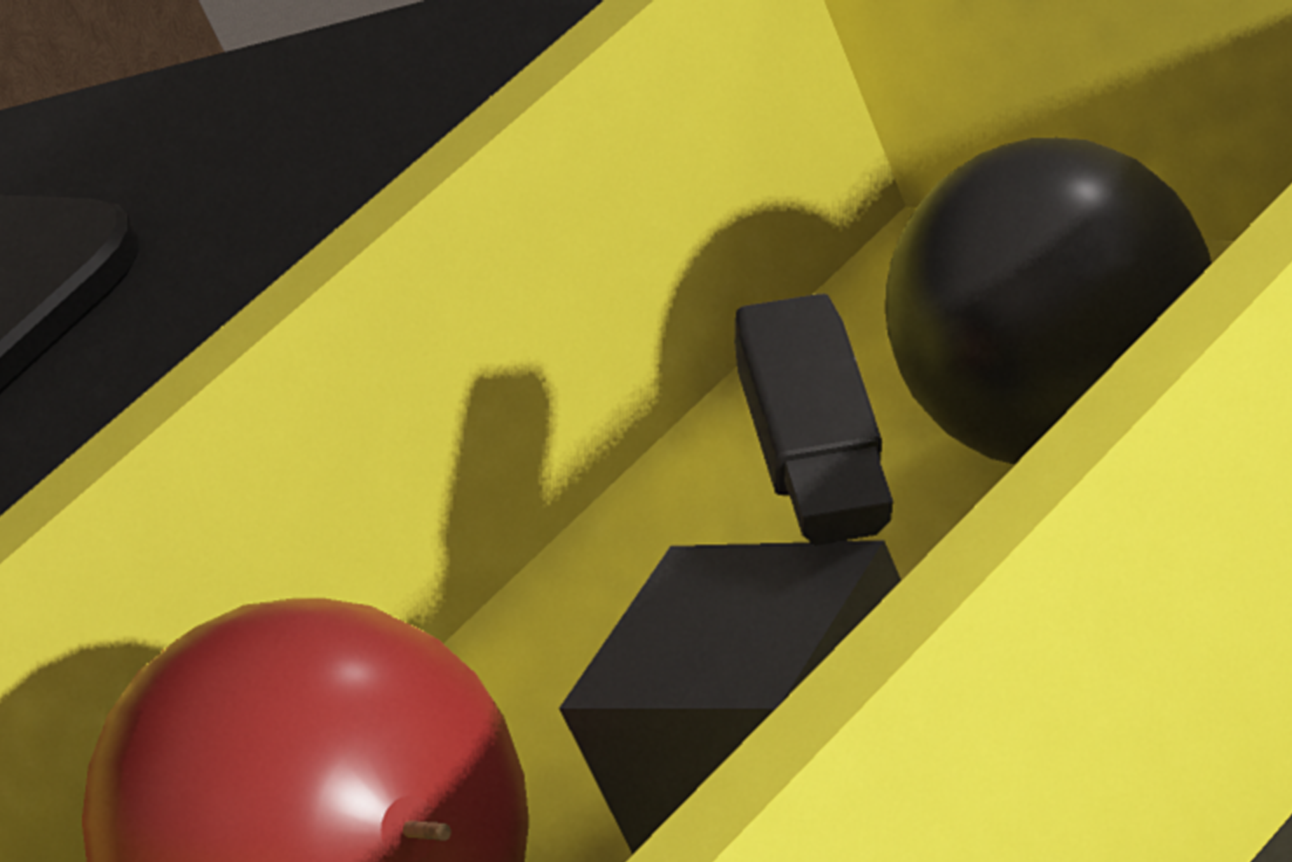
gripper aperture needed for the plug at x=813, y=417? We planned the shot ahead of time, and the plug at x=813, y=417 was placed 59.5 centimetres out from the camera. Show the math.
Depth ~ 59.5 cm (your figure)
Endpoints: (757, 436), (869, 402)
Apparent size = sqrt((869 - 757)**2 + (436 - 402)**2) = 117 px
Focal length ~ 3760 px
True size = depth * apparent size / focal length = 59.5 * 117 / 3760 = 1.9 cm
